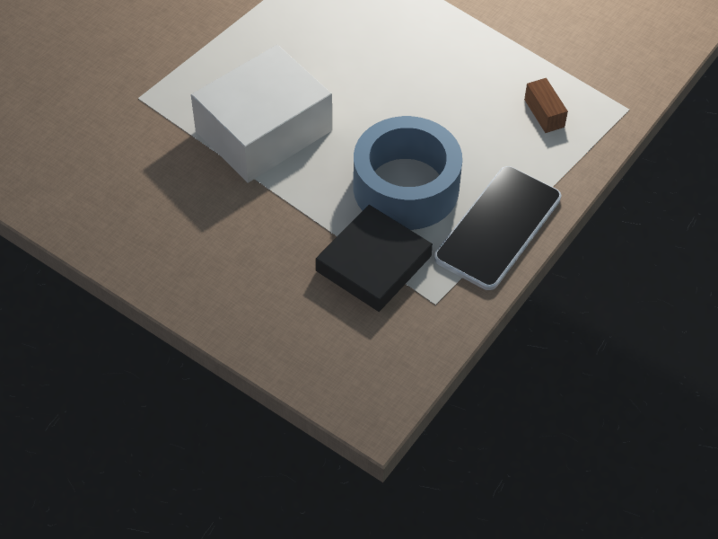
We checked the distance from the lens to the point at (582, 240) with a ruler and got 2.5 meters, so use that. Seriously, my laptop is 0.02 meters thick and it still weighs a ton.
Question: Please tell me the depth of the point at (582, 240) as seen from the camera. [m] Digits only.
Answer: 2.5

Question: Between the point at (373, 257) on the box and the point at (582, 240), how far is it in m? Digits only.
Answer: 1.23

